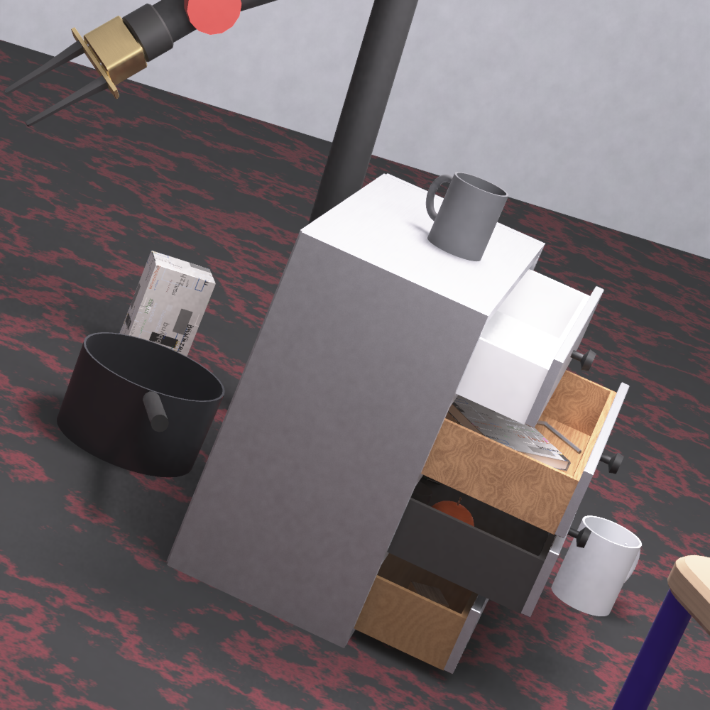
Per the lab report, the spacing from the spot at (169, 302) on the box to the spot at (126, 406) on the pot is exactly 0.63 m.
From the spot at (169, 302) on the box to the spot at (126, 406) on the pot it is 0.63 m.
